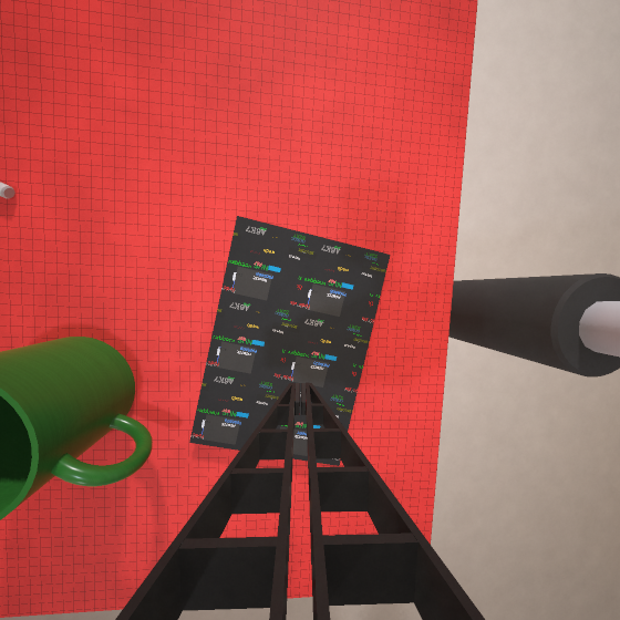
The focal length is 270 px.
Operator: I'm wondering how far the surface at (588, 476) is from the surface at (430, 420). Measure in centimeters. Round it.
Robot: 137
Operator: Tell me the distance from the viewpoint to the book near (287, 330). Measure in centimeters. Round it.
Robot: 21
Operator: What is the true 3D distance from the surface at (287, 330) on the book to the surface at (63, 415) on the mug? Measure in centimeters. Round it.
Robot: 14
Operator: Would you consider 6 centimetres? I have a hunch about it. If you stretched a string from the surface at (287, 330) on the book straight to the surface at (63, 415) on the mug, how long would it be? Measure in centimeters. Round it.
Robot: 14
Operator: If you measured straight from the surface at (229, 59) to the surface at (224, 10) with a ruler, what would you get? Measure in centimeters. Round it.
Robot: 3
